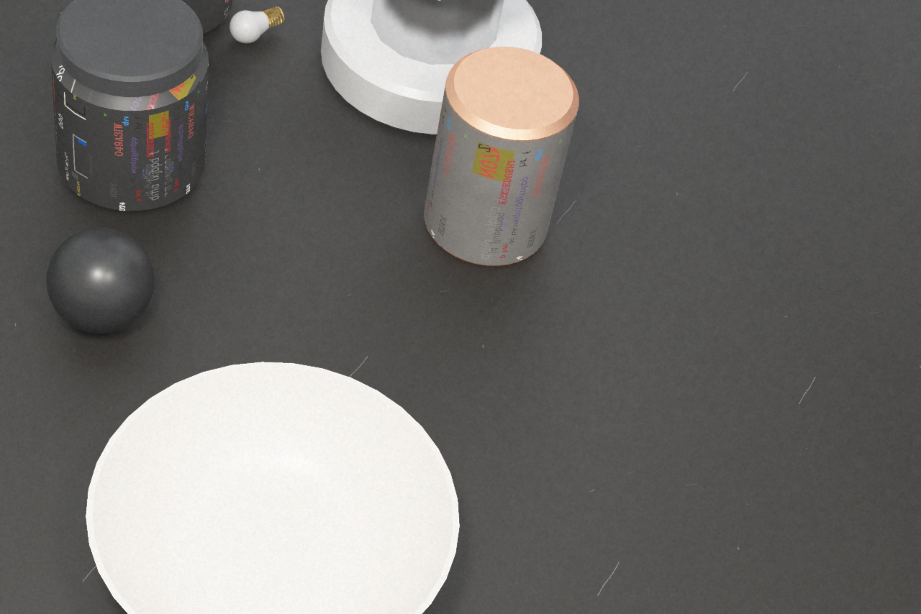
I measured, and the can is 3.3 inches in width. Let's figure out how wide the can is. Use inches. 3.3 inches
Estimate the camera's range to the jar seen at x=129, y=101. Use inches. about 44 inches
